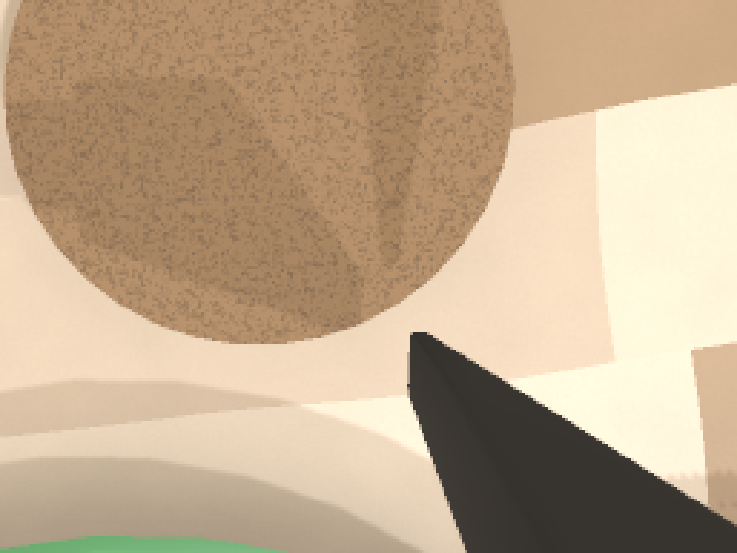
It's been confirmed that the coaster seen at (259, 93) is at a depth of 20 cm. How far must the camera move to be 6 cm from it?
It works out to 14 cm.

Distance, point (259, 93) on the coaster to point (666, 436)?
13.7 cm

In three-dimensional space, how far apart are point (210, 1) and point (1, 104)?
It comes to 5.7 cm.

